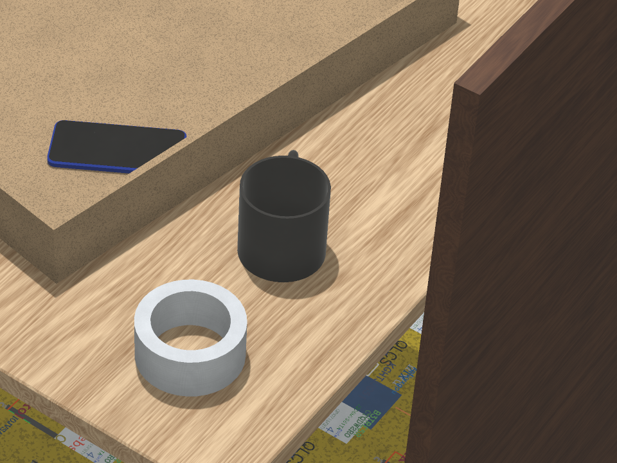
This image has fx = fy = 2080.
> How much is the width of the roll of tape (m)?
about 0.1 m
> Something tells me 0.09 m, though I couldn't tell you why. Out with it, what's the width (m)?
about 0.1 m
